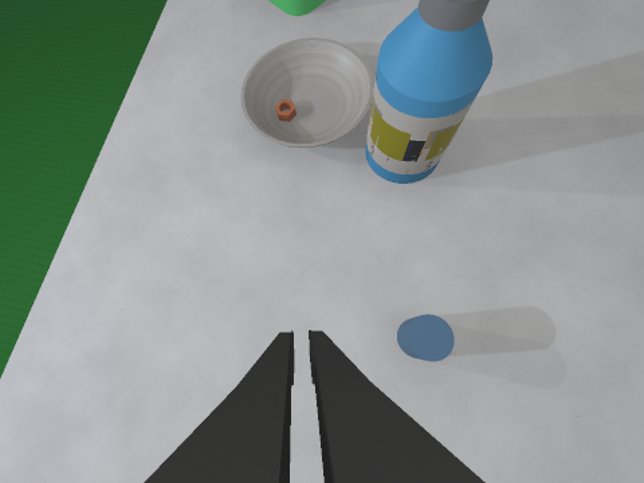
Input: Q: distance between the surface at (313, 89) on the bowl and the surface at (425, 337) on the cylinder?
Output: I get 8.9 in.
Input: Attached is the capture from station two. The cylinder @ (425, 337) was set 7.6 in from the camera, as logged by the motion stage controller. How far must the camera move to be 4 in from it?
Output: Going by the figure you gave, it's 3.6 in.
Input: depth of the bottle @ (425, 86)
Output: The depth is 6.6 in.
